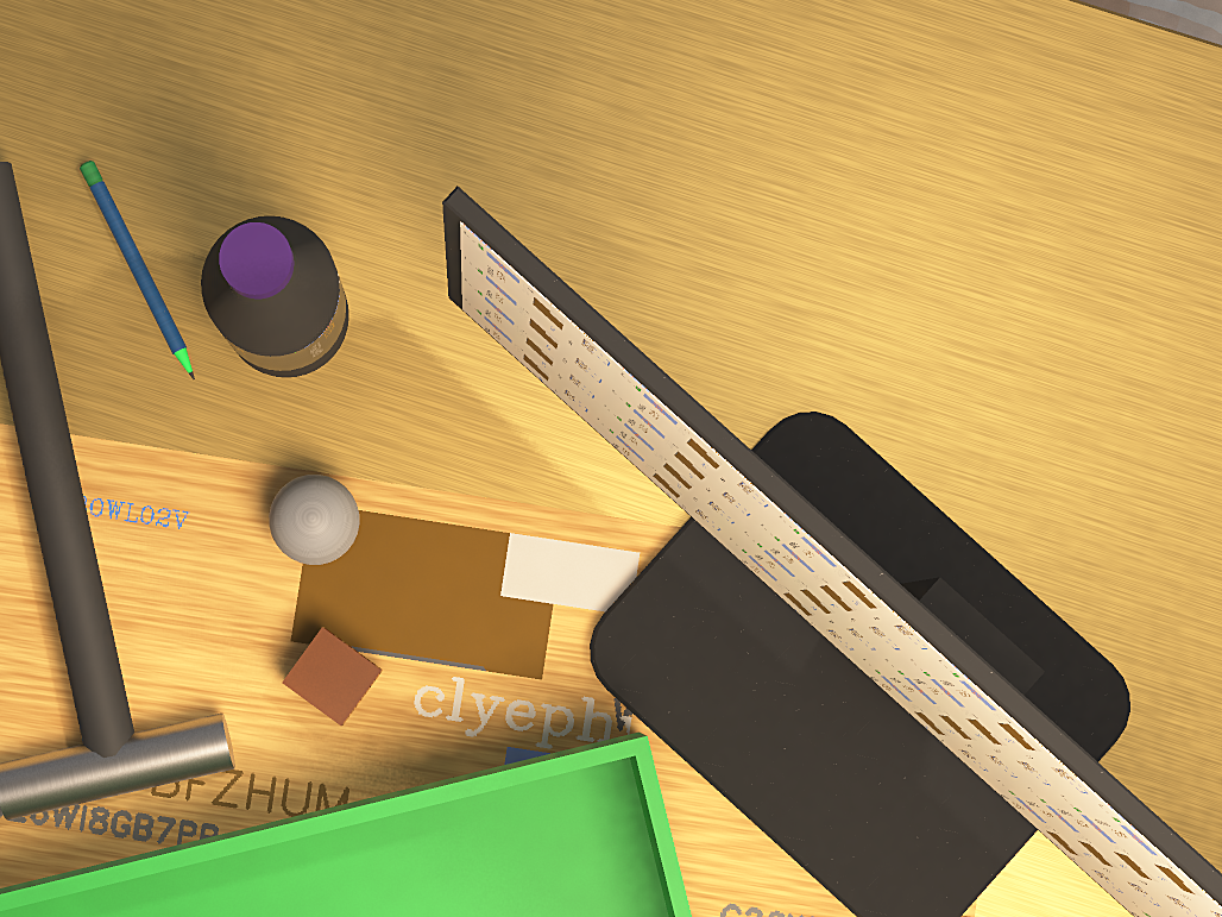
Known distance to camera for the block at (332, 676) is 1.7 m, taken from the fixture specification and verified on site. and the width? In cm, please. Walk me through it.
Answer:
Distance = 170.0 cm (given)
Opposite edges: (302, 654), (361, 697)
Span in pixels = √((361 − 302)² + (697 − 654)²) = 73 px
Focal length ≈ 3320 px
True span = distance × span in pixels ÷ focal length = 170.0 × 73 ÷ 3320 = 3.7 cm
